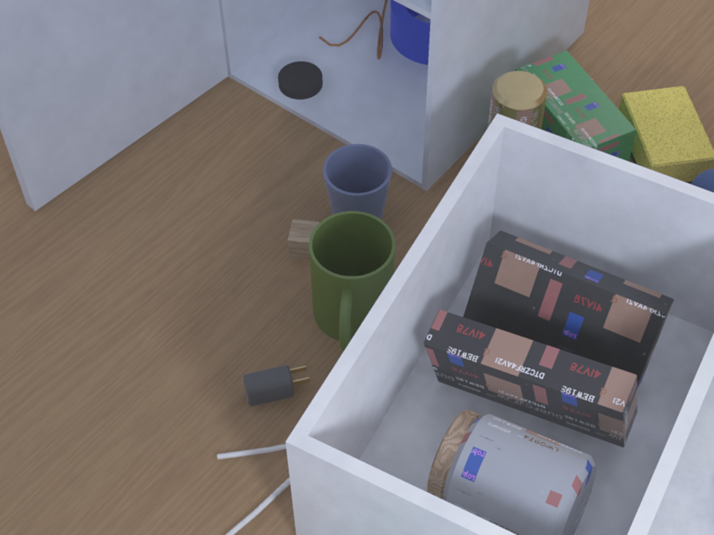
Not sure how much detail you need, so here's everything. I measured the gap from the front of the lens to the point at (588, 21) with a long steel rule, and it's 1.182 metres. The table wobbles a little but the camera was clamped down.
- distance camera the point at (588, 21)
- The answer is 1.182 metres.
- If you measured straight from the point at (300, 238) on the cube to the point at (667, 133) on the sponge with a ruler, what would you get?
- 0.335 metres
